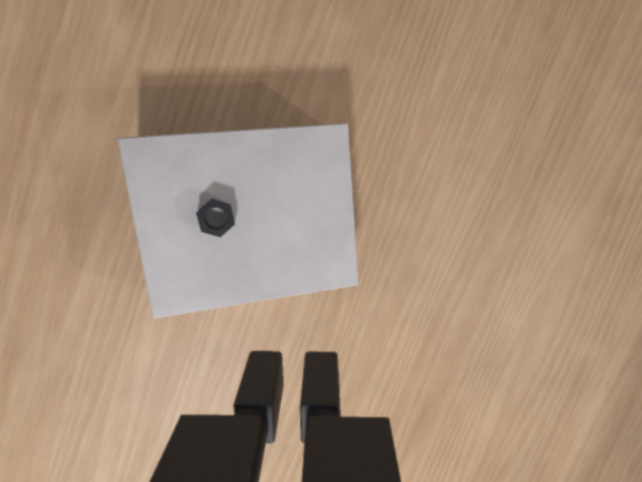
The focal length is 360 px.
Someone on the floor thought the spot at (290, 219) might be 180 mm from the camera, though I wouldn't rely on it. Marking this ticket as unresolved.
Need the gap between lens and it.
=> 222 mm
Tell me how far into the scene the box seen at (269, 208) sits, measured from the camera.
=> 217 mm
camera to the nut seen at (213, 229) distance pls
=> 202 mm
